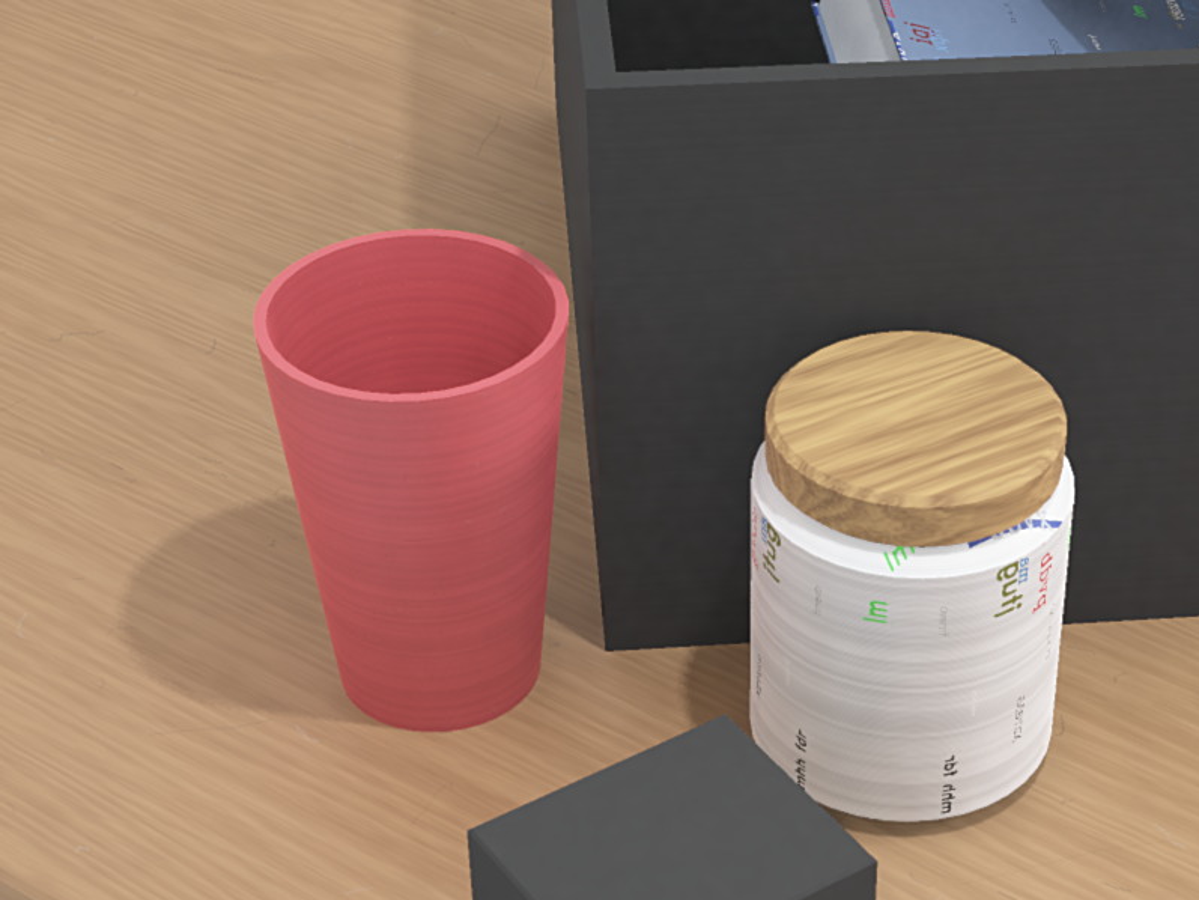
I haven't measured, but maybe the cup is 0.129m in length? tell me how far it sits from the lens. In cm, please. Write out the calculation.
Physical span ~ 12.8 cm
Endpoints: (390, 231), (509, 710)
Apparent span = sqrt((509 - 390)**2 + (710 - 231)**2) = 494 px
Focal length ~ 2830 px
Depth = focal length * physical span / apparent span = 2830 * 12.8 / 494 = 73.3 cm
